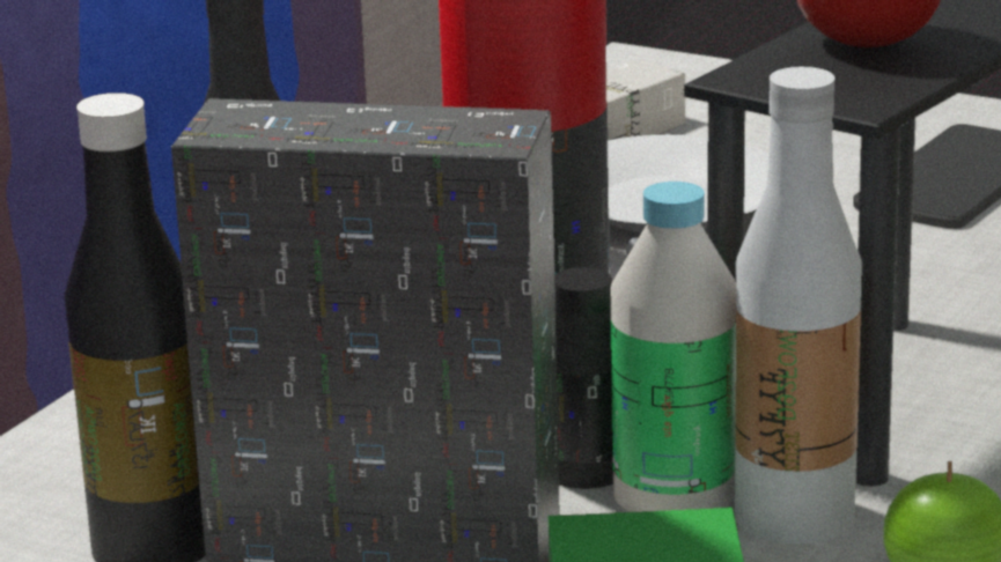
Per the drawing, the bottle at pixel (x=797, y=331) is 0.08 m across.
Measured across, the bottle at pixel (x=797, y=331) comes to 0.08 m.
